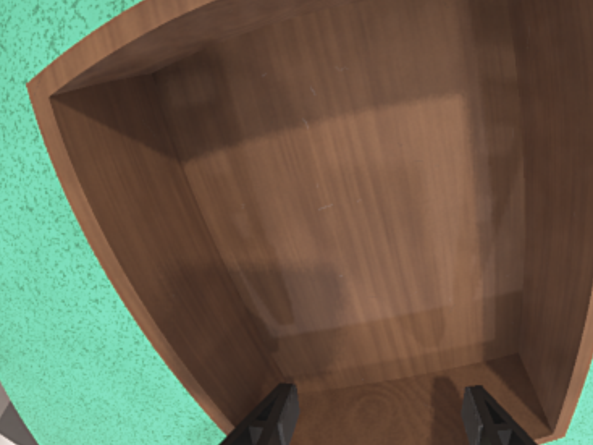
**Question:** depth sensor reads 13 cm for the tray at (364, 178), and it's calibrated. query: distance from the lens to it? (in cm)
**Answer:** 13 cm

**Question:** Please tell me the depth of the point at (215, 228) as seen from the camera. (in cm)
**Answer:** ~14.9 cm

